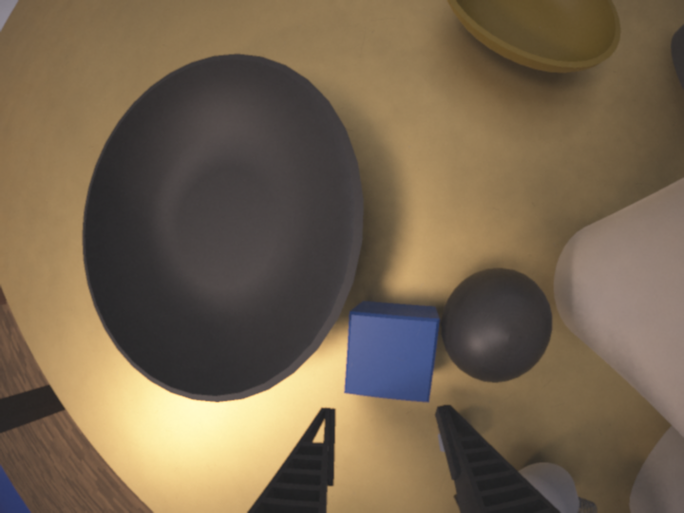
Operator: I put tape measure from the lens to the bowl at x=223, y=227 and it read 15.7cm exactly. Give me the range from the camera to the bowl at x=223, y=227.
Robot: 15.7cm.
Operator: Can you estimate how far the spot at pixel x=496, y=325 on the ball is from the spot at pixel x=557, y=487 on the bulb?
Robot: 8.9cm.
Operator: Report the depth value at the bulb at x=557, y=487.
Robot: 9.6cm.
